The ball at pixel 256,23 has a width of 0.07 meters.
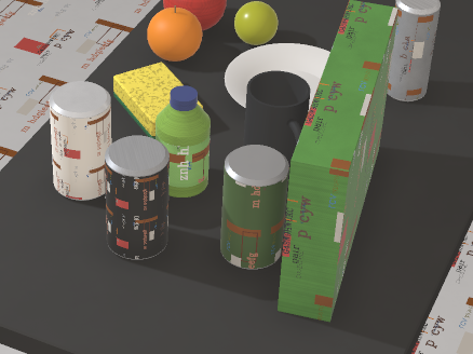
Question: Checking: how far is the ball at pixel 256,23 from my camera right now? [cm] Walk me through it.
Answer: True span = 7.0 cm (as stated)
Edge pixels: (234, 23), (276, 23)
Span in pixels = 276 - 234 = 42 px
Focal length ≈ 1330 px
Distance from the camera = focal length * true span / span in pixels = 1330 * 7.0 / 42 = 221.7 cm
